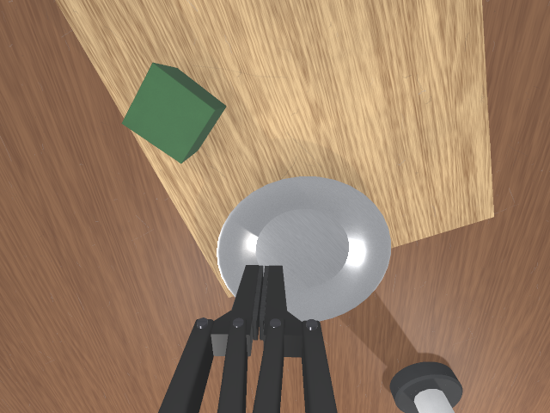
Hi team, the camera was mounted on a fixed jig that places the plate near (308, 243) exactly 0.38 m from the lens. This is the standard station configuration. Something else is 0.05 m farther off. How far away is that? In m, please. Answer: 0.43
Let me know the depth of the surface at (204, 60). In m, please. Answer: 0.292
